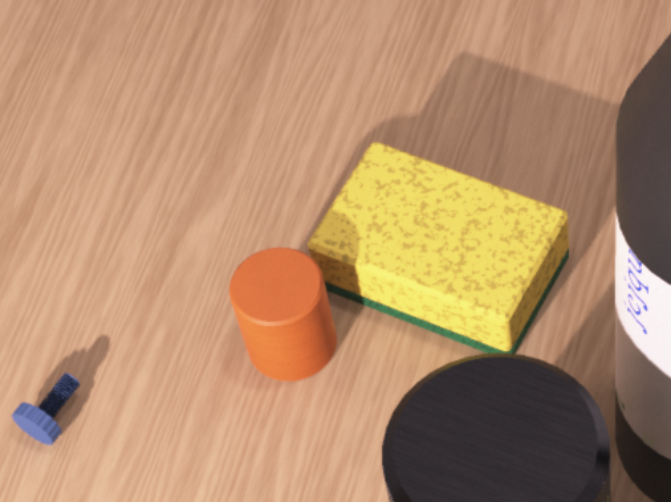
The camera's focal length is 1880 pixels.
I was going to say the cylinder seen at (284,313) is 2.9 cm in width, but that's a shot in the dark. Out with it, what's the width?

3.5 cm

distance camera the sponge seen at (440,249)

73.5 cm

